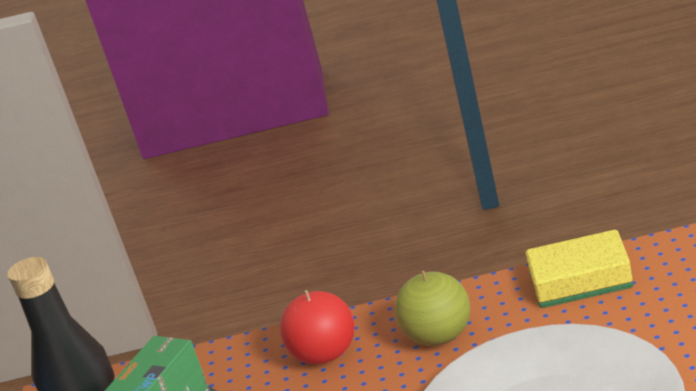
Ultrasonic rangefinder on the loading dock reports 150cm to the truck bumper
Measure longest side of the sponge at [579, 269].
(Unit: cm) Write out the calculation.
Distance from the camera ≈ 134.1 cm
Edge pixels: (531, 279), (628, 257)
Span in pixels = √((628 - 531)² + (279 - 257)²) = 99 px
Focal length ≈ 1490 px
Actual span = distance from the camera × span in pixels / focal length = 134.1 × 99 / 1490 = 8.9 cm
